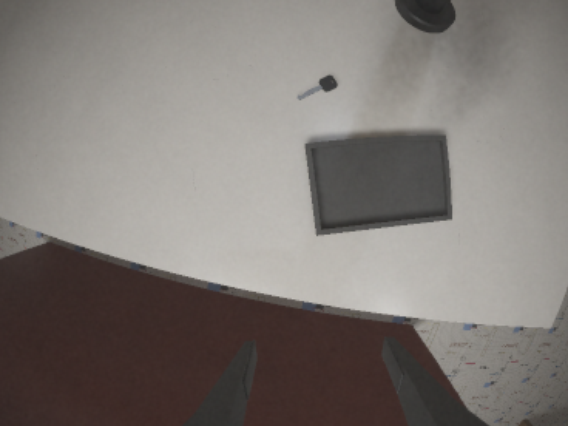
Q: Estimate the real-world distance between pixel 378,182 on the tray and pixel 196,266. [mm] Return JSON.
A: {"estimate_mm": 261}
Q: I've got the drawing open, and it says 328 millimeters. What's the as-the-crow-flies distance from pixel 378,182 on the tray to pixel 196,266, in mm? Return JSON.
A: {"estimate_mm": 328}
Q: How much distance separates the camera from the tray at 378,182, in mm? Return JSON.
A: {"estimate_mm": 392}
